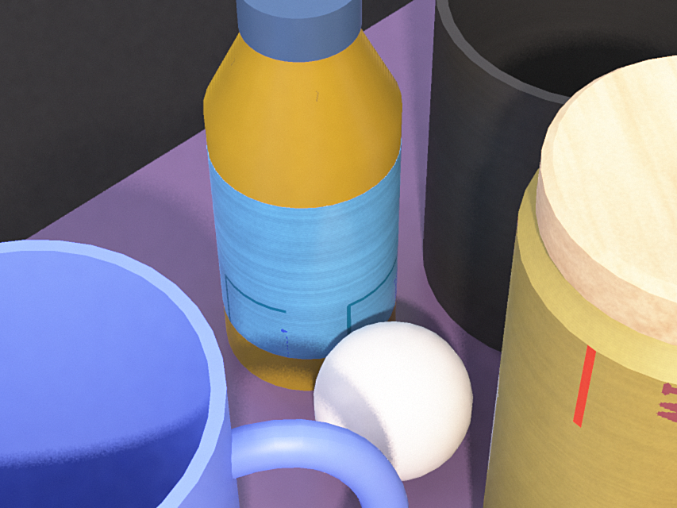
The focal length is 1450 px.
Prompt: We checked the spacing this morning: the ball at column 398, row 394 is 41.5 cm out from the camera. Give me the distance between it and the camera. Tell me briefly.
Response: 41.5 cm from the camera.

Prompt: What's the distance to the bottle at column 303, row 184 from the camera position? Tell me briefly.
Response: 40.1 cm from the camera.

